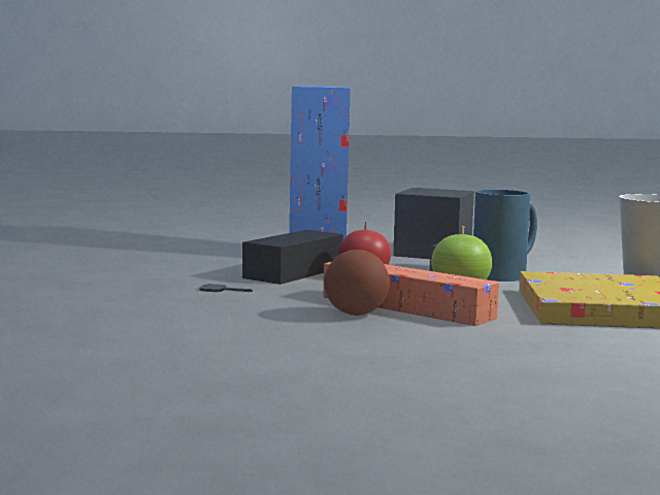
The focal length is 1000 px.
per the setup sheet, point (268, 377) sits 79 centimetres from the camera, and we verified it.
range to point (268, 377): 79 centimetres.
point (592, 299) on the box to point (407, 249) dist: 39 centimetres.
